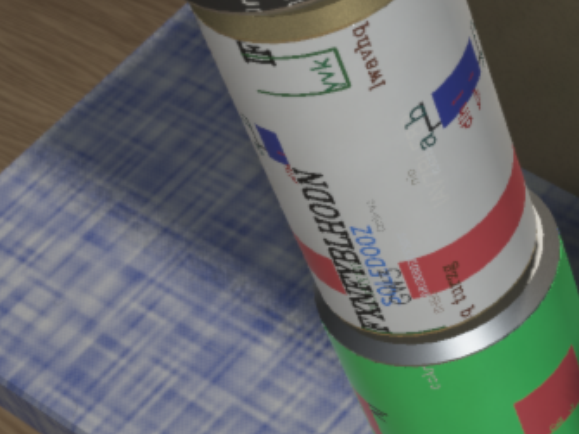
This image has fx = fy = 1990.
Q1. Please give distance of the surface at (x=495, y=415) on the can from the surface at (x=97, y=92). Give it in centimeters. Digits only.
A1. 33

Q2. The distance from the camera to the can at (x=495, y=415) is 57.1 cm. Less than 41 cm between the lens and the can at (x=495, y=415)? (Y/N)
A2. N

